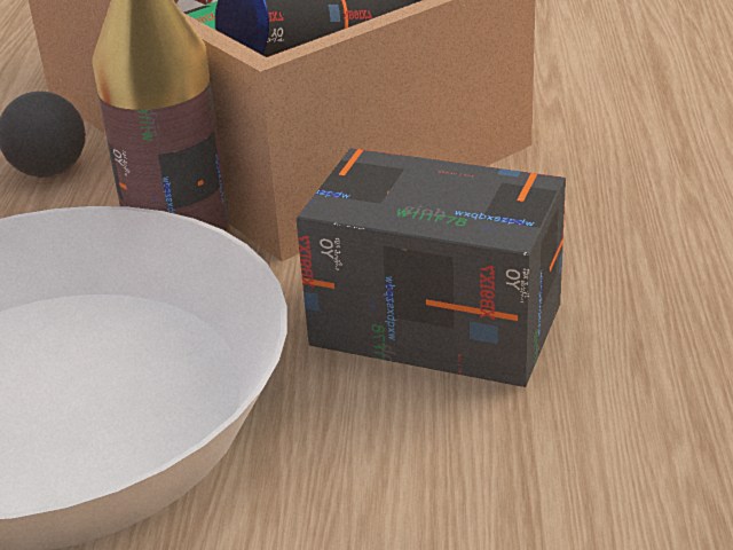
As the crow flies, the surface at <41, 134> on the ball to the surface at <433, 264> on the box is 31.1 centimeters.
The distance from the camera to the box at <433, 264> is 59.4 centimeters.
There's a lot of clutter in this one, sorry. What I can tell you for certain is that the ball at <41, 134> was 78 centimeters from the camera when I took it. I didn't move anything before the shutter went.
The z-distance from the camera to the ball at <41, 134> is 78 centimeters.
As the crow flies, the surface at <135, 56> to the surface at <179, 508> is 23.4 centimeters.
